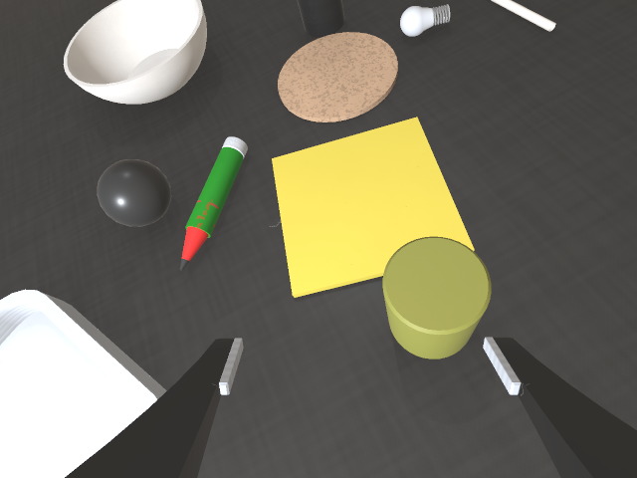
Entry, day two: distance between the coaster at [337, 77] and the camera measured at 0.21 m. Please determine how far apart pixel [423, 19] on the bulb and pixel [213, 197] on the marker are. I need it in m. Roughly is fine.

0.15 m

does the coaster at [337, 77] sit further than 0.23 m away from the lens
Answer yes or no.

No

